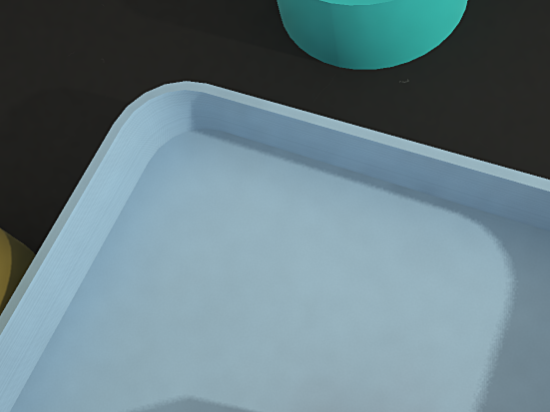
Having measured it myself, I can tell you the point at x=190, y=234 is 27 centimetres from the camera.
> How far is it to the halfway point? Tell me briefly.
That would be 13.5 centimetres.
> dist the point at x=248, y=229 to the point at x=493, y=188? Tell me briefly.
Straight line: 9.7 centimetres.
